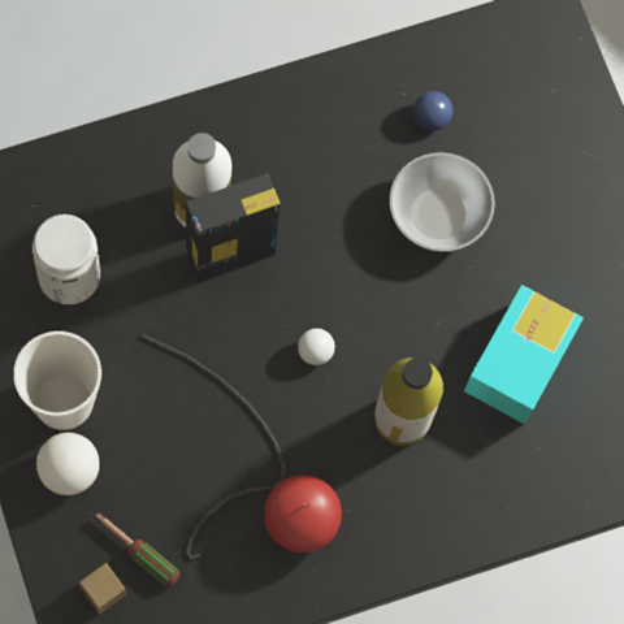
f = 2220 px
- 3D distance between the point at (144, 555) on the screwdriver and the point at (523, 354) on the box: 1.5 ft.
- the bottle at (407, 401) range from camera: 7.5 ft.
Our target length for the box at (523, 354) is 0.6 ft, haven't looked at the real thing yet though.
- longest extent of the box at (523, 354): 0.4 ft.
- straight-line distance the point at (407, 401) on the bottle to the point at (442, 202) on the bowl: 1 ft.
